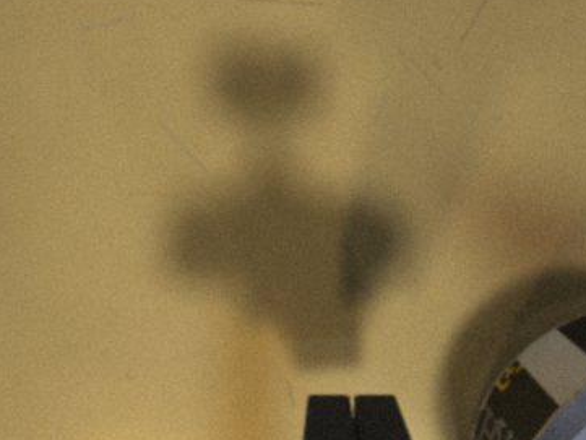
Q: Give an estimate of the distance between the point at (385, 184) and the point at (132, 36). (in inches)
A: It's about 2.7 inches.
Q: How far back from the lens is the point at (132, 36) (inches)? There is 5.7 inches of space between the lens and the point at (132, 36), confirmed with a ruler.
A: The depth is 5.7 inches.
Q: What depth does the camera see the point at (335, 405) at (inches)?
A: The camera is 5.3 inches from the point at (335, 405).
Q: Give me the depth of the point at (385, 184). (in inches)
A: That's 6.1 inches.
